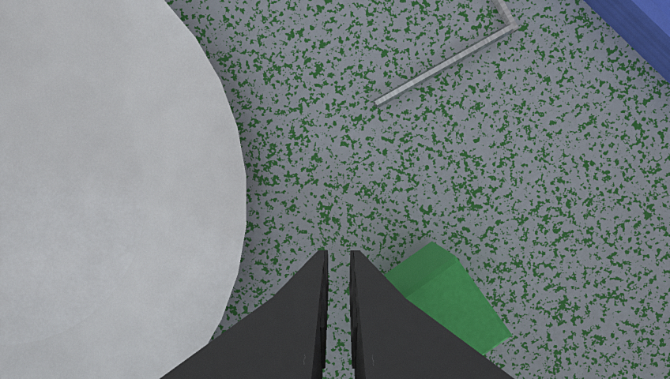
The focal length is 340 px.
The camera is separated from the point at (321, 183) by 15 cm.
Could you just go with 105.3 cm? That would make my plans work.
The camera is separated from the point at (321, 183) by 15 cm.
